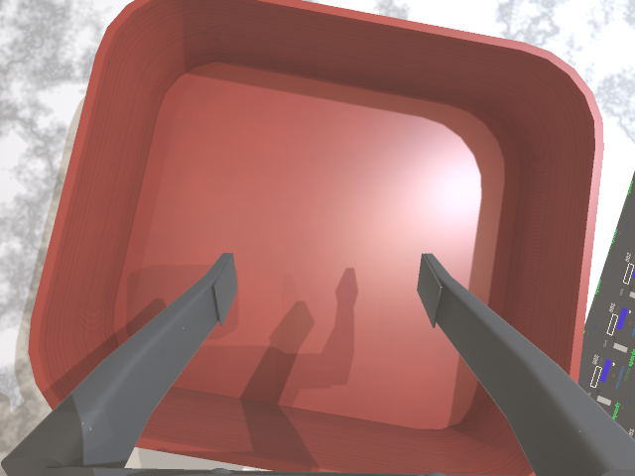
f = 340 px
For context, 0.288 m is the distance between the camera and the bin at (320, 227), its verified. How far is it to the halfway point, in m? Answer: Going by the figure you gave, it's 0.144 m.
